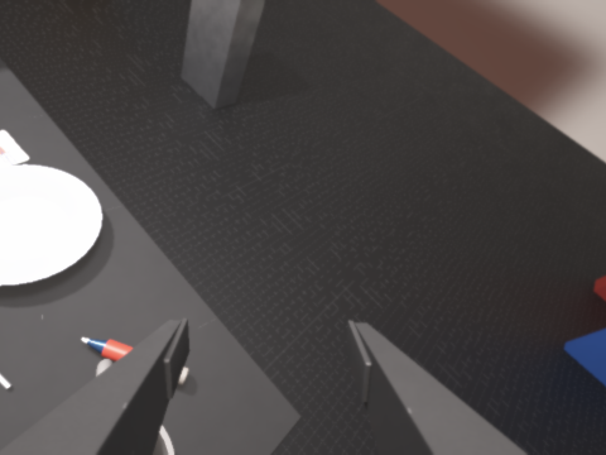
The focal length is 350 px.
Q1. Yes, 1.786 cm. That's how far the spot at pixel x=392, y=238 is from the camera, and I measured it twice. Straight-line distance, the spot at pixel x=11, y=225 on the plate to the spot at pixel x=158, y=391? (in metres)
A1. About 0.349m apart.

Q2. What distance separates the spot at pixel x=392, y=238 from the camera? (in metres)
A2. I think there's been a mix-up: it looks like 1.786m, not 1.786 cm.

